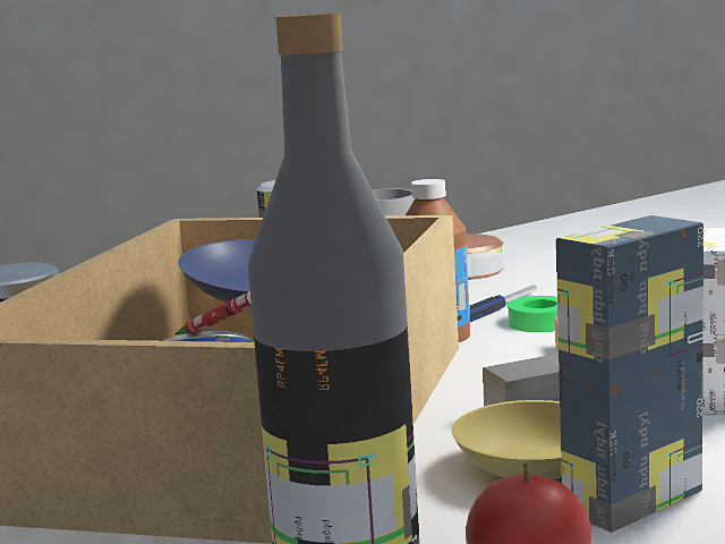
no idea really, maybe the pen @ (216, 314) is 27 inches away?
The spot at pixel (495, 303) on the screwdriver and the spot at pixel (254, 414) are 20 inches apart.
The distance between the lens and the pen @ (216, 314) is 33 inches.
